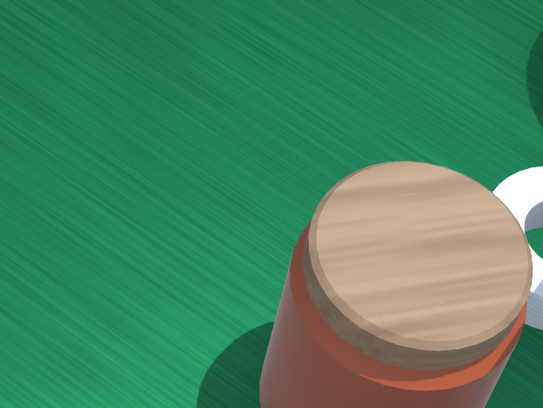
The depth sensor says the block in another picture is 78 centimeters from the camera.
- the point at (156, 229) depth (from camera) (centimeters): 59
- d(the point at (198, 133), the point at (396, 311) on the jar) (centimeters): 18
